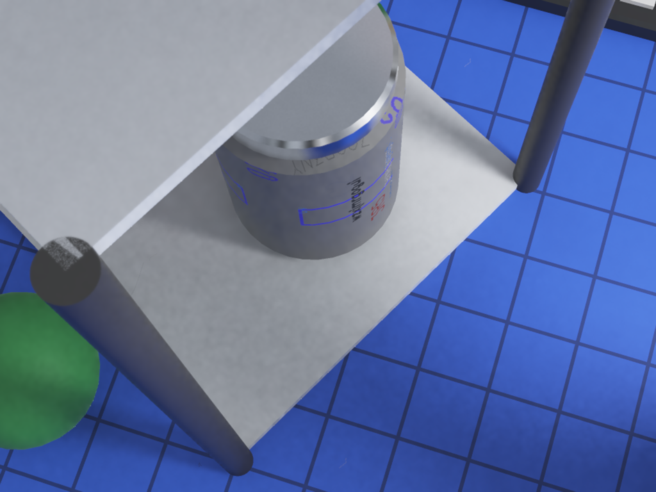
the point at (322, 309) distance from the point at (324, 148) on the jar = 13.2 centimeters.
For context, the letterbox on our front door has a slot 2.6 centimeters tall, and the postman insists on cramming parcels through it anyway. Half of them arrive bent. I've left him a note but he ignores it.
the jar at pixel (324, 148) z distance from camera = 41.1 centimeters.
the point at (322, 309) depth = 52.8 centimeters.
